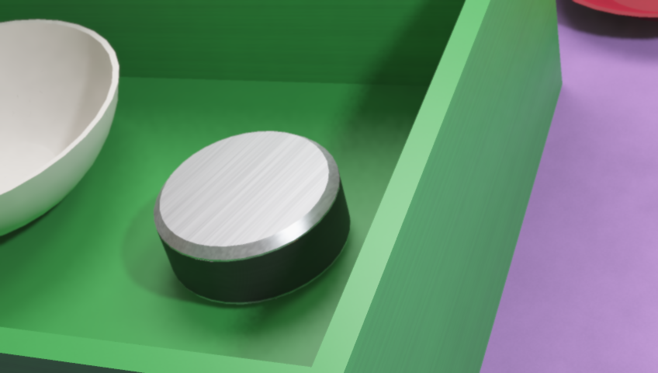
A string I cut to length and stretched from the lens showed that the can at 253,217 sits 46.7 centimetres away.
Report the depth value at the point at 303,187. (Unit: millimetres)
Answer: 475 mm
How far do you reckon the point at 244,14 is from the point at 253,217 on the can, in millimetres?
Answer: 149 mm
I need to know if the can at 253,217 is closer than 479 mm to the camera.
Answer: Yes
